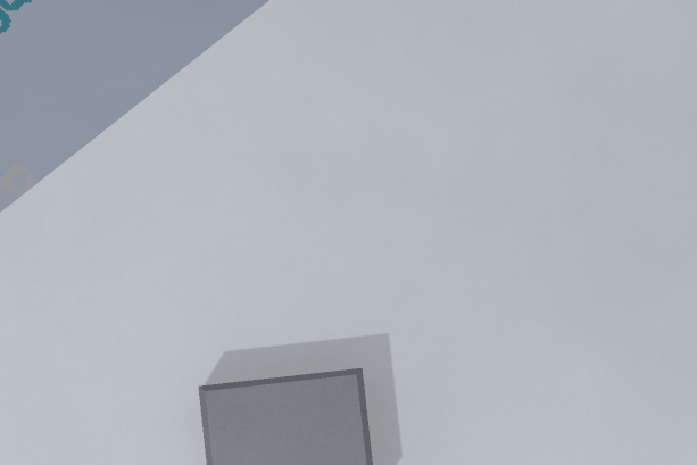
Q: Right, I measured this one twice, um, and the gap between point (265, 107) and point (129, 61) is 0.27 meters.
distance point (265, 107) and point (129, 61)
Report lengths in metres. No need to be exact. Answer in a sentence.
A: That's given as 0.27 meters.
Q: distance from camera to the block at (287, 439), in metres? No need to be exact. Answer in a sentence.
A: The depth is 0.77 meters.
